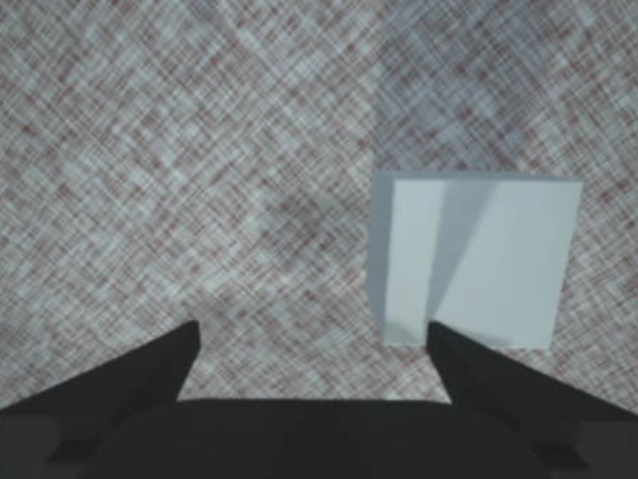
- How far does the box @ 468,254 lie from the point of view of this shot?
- 135 mm
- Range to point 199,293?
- 203 mm
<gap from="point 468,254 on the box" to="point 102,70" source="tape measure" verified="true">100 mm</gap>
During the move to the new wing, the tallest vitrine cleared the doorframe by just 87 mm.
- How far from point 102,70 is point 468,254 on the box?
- 100 mm
